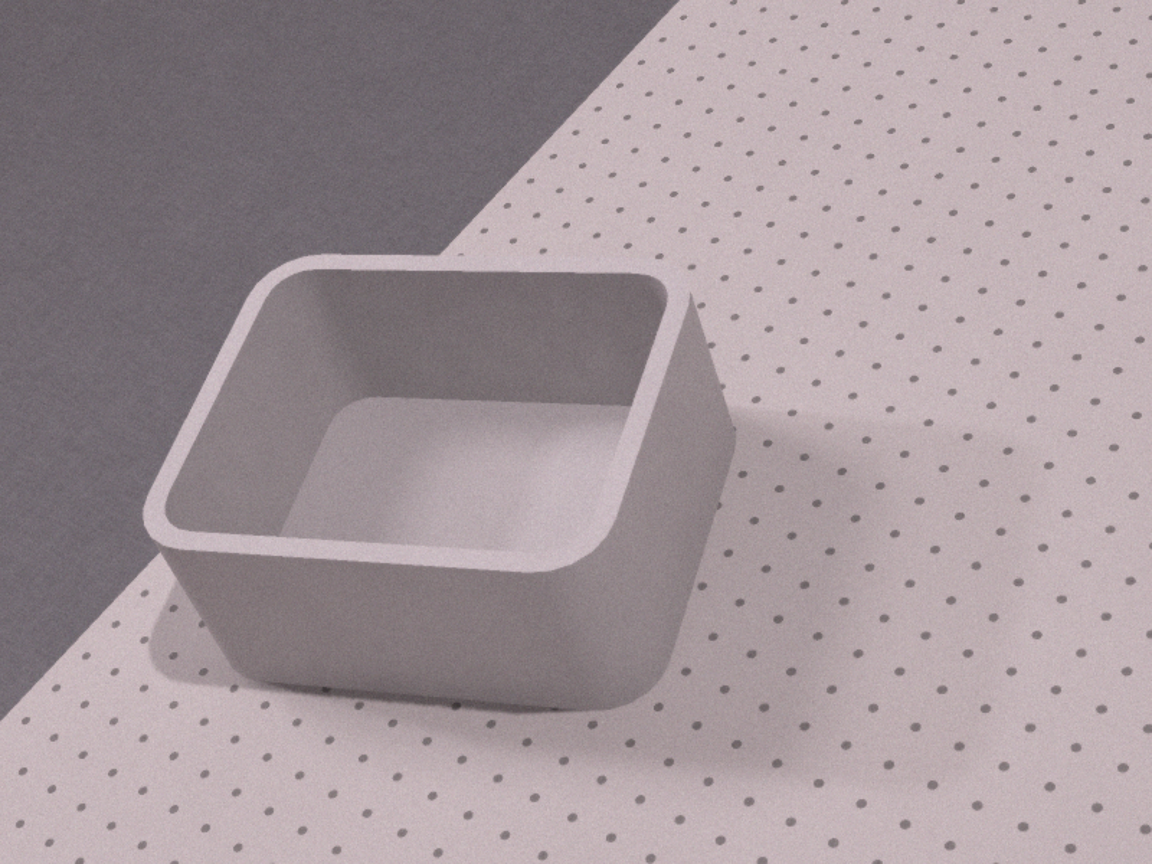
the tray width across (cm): 11
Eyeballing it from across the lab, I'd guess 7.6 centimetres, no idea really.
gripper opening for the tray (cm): 11
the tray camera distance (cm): 49
